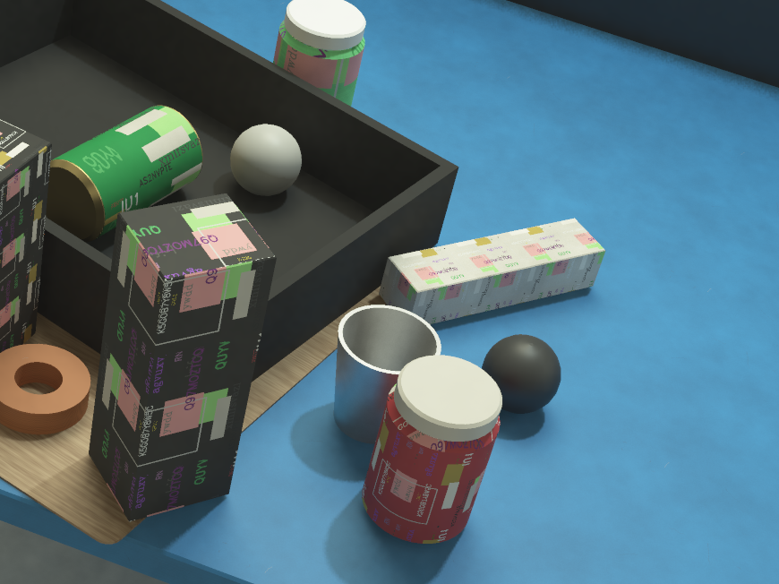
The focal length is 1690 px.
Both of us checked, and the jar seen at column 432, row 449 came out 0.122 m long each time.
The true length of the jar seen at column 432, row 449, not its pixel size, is 0.122 m.
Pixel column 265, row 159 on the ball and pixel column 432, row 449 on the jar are 0.361 m apart.
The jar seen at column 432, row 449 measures 0.07 m across.
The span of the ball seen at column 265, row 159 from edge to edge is 0.055 m.
